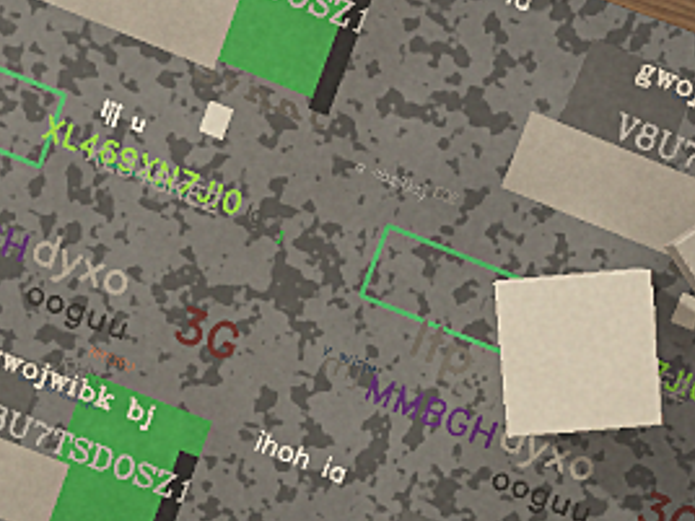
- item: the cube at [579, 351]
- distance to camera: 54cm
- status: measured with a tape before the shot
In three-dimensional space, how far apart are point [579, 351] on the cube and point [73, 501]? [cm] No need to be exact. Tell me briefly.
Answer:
34cm
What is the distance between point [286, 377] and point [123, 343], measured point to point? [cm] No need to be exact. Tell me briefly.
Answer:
I get 10cm.
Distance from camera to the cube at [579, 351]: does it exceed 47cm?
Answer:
Yes
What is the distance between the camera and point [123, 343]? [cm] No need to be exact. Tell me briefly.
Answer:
The depth is 67cm.
